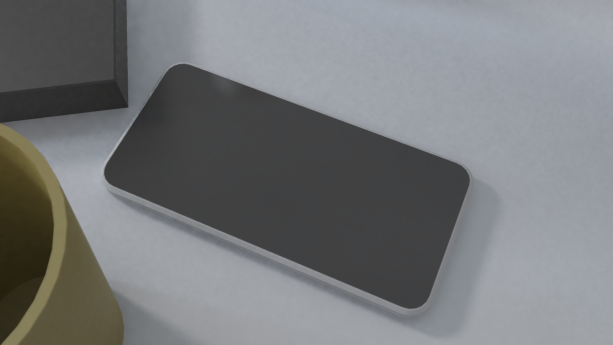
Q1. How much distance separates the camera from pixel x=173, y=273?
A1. 0.249 metres

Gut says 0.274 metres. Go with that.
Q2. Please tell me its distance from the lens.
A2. 0.249 metres

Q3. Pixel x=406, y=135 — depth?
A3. 0.276 metres

